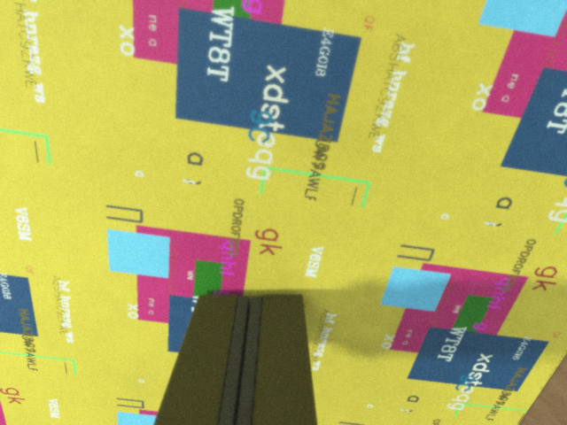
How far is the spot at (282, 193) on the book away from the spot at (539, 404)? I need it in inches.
approx. 4.3 in

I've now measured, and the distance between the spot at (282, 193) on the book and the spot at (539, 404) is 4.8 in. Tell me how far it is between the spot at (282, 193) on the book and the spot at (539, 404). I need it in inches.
4.8 in

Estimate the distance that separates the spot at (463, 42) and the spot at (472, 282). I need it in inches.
approx. 2.2 in

